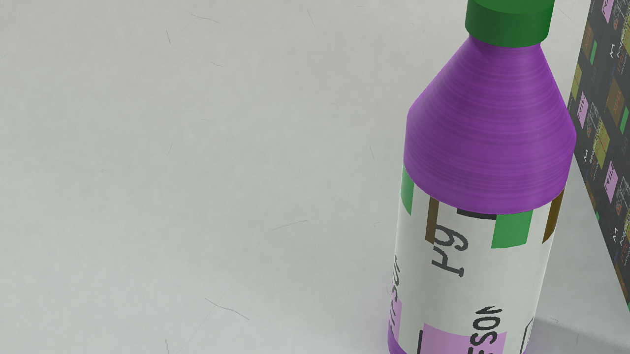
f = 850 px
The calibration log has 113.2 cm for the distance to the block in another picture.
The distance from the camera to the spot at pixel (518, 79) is 30.5 cm.
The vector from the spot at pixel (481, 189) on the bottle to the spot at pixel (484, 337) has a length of 8.1 cm.
